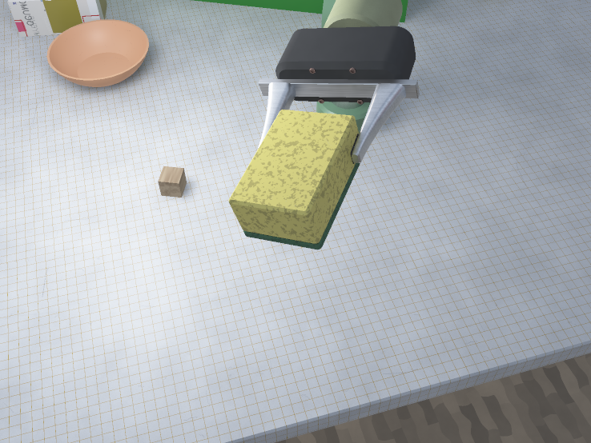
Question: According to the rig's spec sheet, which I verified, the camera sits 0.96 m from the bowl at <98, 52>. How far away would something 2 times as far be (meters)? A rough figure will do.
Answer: That comes to 1.92 m.

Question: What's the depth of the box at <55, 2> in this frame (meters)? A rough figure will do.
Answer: 0.96 m.

